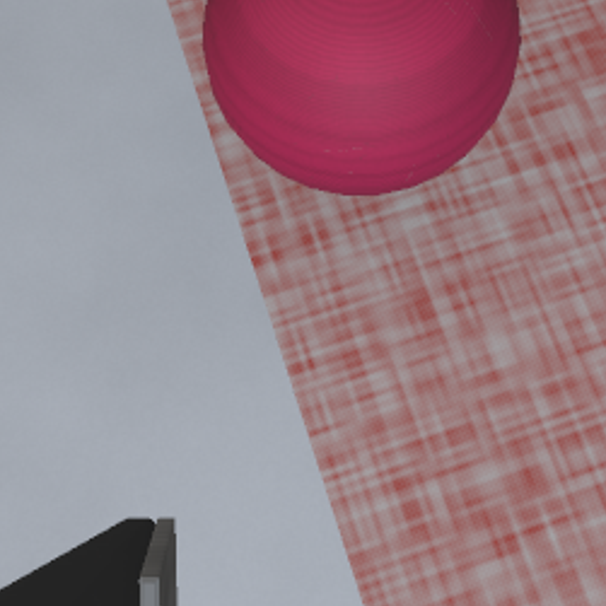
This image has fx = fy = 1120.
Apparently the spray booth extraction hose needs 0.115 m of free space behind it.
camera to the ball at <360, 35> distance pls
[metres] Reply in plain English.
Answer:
It's about 0.172 m away.
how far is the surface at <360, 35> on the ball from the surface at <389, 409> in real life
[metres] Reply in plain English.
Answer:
Roughly 0.071 m.
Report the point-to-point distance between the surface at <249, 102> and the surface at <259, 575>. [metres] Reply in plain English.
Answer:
Somewhere around 0.082 m.
